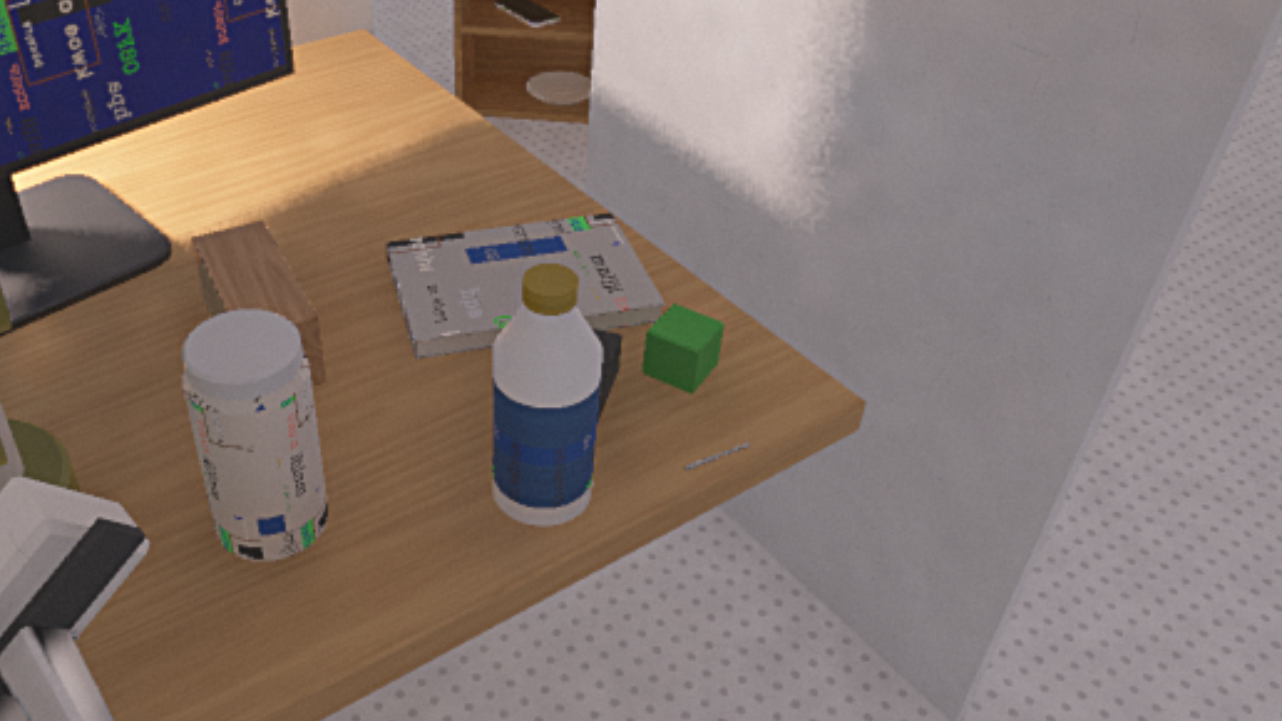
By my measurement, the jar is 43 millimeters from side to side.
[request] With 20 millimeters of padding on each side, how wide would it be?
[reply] 83 millimeters
